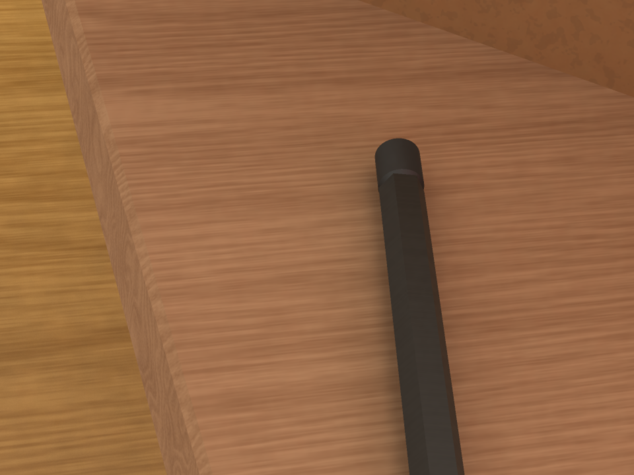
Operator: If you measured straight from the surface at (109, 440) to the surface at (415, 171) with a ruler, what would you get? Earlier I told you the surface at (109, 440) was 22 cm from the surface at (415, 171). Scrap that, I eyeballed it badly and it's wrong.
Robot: 76 cm
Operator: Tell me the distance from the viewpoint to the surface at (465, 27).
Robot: 42 cm
